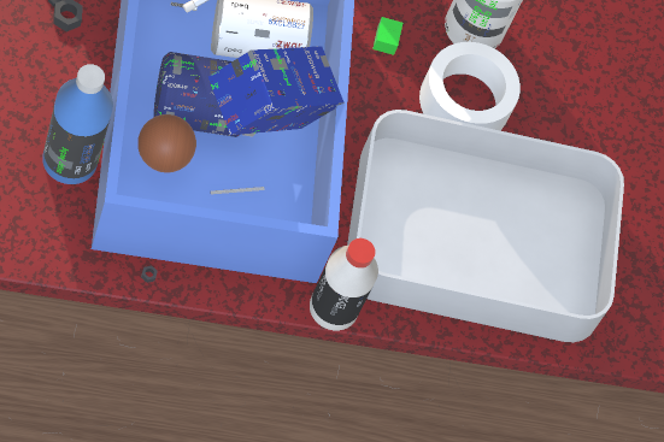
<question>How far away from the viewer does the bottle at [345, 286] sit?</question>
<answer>3 m</answer>
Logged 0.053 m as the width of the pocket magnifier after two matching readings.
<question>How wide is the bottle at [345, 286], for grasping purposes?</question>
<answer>0.05 m</answer>
